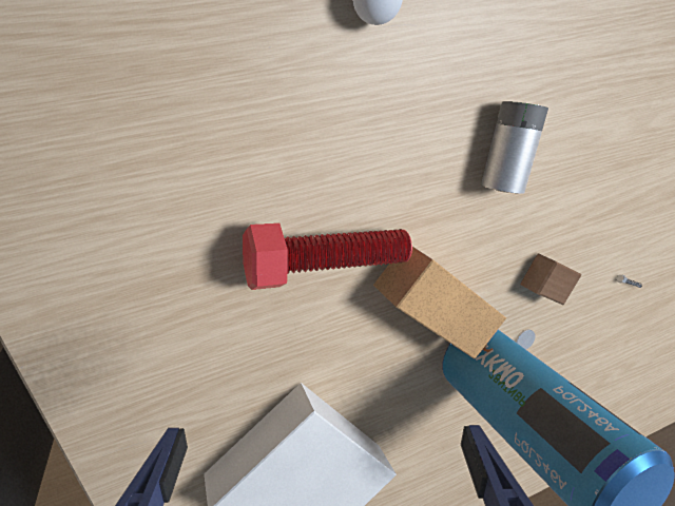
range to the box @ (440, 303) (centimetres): 26
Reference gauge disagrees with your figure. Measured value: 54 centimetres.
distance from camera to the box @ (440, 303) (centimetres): 54
